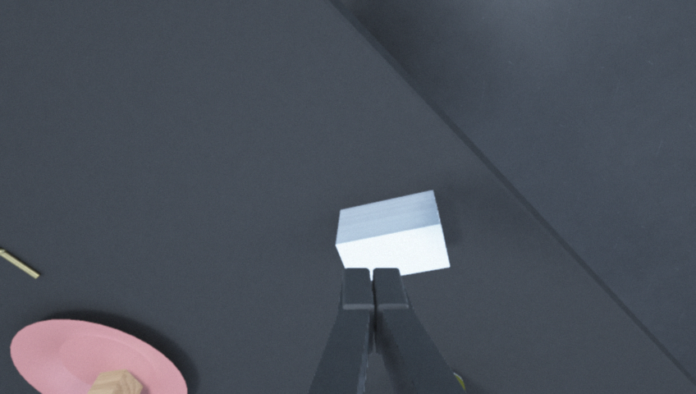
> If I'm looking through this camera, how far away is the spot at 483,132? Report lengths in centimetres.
around 123.3 cm
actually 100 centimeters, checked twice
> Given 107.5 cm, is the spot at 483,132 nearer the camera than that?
yes
